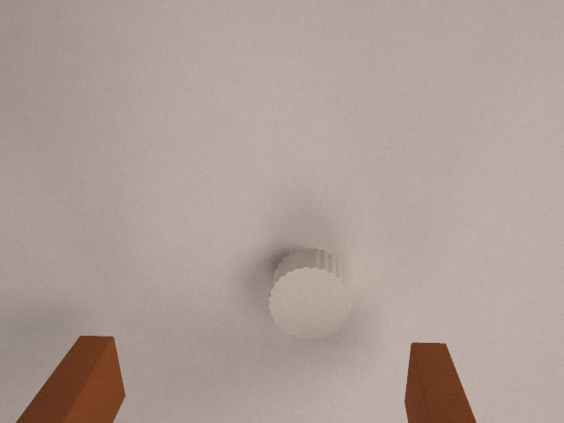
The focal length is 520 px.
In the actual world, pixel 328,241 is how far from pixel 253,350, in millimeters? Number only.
40

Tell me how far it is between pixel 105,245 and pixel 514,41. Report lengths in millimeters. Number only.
114

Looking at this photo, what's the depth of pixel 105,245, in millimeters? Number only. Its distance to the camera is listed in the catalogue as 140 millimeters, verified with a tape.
140

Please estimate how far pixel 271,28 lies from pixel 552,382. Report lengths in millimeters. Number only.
124

